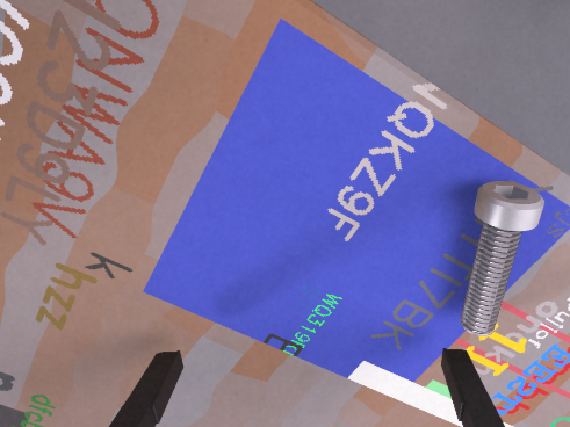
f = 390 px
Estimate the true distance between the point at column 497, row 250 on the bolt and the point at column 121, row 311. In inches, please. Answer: 5.4 inches
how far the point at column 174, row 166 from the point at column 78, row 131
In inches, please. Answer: 1.1 inches
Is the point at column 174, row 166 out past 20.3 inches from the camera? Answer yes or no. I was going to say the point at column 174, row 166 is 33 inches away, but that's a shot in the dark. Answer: no
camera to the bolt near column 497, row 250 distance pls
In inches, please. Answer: 4.5 inches
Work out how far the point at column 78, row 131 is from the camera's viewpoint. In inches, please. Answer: 4.9 inches
